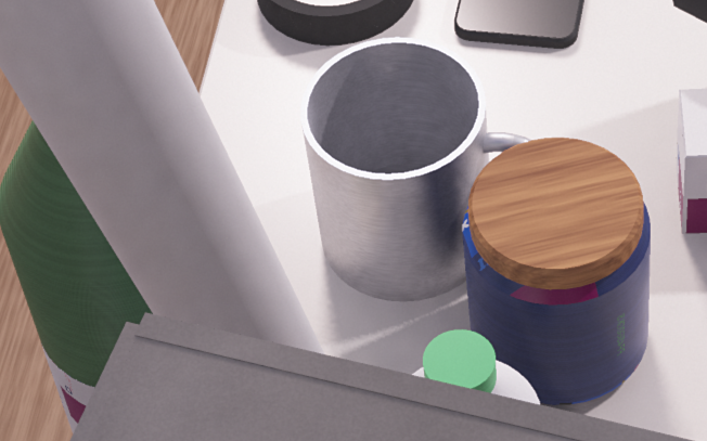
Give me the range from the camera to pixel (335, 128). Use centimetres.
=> 113.8 cm.
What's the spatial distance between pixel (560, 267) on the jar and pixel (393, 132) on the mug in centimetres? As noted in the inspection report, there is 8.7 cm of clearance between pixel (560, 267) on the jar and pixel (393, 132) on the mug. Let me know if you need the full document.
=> 8.7 cm.
